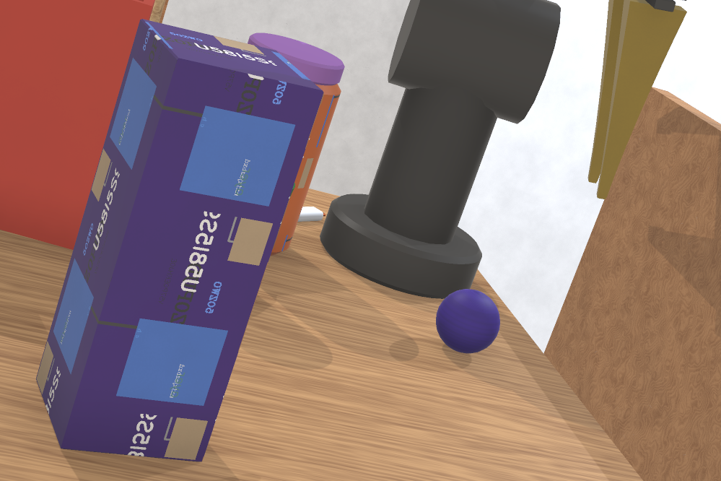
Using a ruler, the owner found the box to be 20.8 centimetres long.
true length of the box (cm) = 20.8
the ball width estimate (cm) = 4.3
